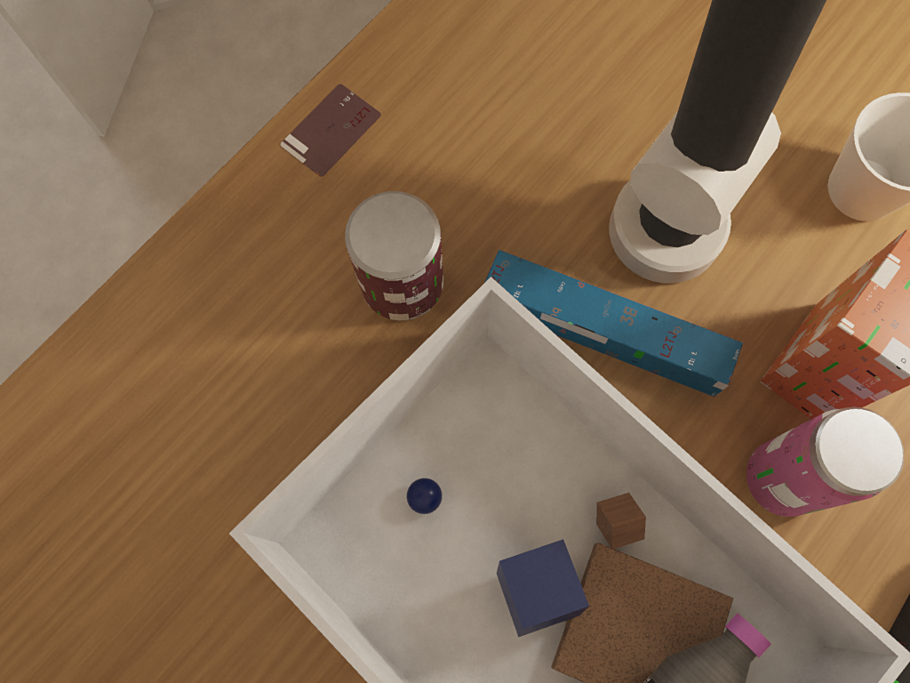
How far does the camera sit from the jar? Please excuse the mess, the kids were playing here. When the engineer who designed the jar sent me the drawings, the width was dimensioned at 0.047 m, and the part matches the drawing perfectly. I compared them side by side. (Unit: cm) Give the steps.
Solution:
Real size ~ 4.7 cm (as stated)
Endpoints: (813, 418), (835, 506)
Size in pixels = sqrt((835 - 813)**2 + (506 - 418)**2) = 91 px
Focal length ~ 850 px
Depth = focal length * real size / size in pixels = 850 * 4.7 / 91 = 43.9 cm
